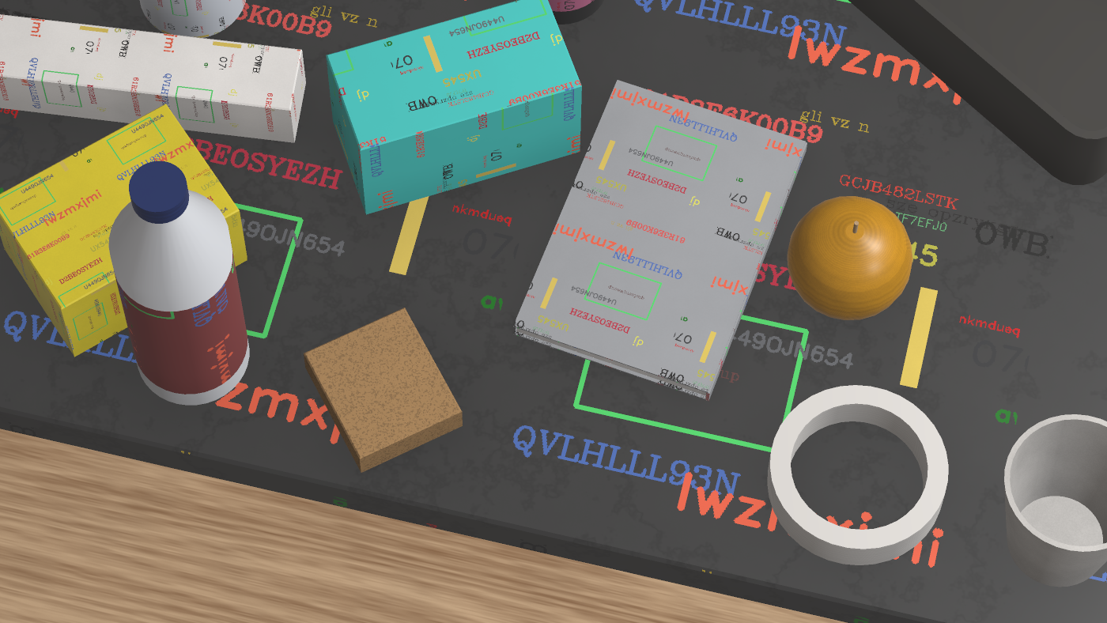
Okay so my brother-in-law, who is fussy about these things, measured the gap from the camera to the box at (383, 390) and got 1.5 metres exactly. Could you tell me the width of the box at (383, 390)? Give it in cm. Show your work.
Depth = 150.0 cm (from the question)
Endpoints: (331, 416), (434, 362)
Size in the image = sqrt((434 - 331)^2 + (416 - 362)^2) = 116 px
Focal length: about 3320 px
True size = depth * size in the image / focal length = 150.0 * 116 / 3320 = 5.2 cm
